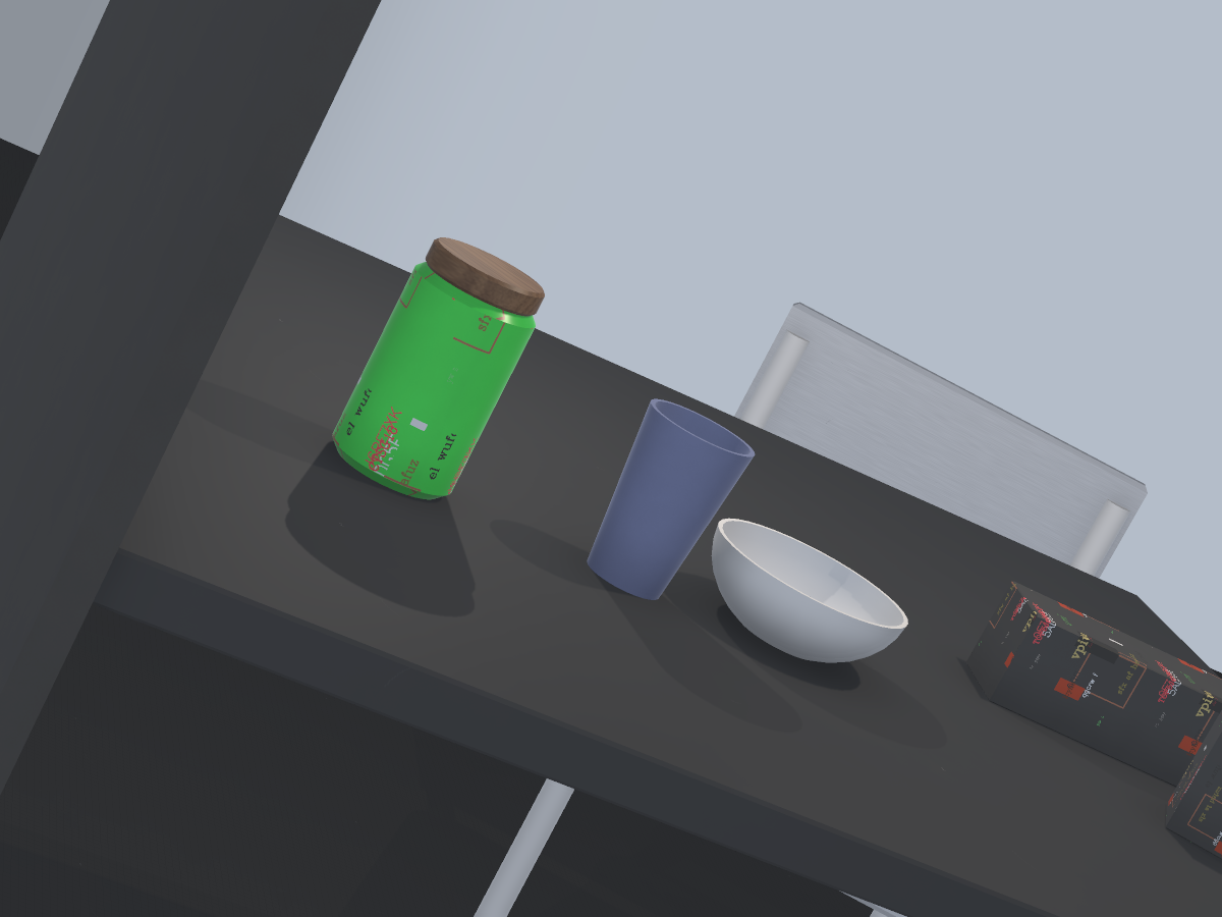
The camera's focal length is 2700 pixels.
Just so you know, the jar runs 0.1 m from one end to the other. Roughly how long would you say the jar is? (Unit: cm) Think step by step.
True span: about 10.0 cm (from the question)
Answer: 10.0 cm
